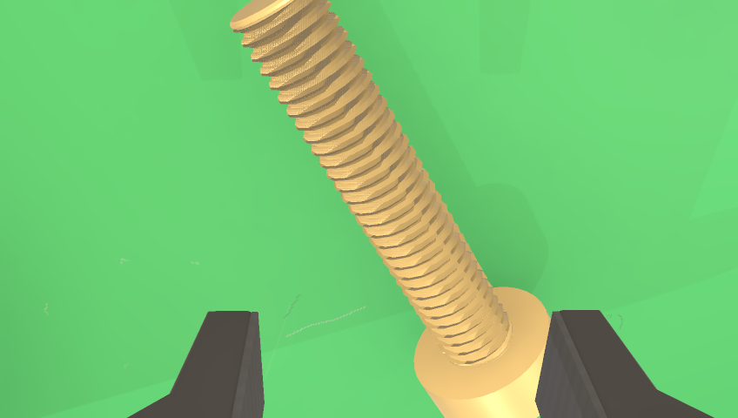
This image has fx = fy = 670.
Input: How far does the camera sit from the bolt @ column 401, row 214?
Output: approx. 118 mm
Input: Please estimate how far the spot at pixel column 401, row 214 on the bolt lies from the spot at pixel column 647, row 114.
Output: approx. 57 mm
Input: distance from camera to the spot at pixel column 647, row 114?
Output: approx. 136 mm
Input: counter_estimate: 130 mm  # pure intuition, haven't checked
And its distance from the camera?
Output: approx. 136 mm
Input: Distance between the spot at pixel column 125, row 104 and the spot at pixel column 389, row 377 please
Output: approx. 88 mm
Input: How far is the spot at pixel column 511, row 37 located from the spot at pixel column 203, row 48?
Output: approx. 57 mm
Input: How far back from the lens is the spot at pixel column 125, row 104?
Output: approx. 127 mm
